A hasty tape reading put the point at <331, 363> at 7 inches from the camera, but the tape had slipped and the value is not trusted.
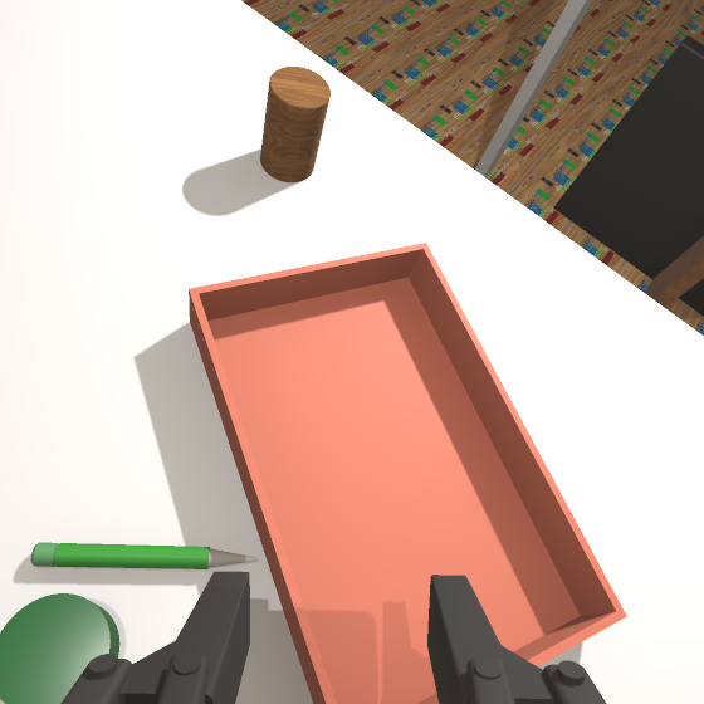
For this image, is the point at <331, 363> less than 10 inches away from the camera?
no
